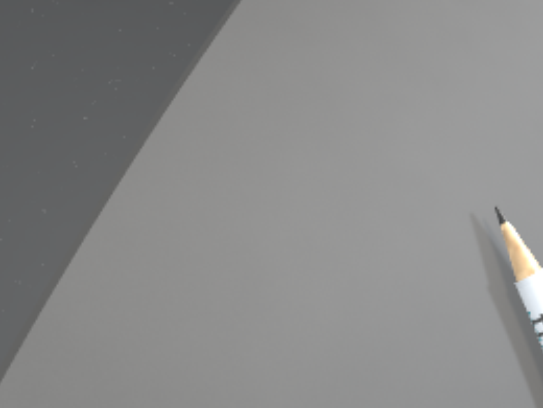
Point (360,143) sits 140mm from the camera.
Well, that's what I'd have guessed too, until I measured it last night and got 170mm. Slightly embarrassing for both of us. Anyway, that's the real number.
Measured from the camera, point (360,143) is 170mm away.
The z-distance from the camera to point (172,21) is 1477mm.
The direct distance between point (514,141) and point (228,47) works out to 114mm.
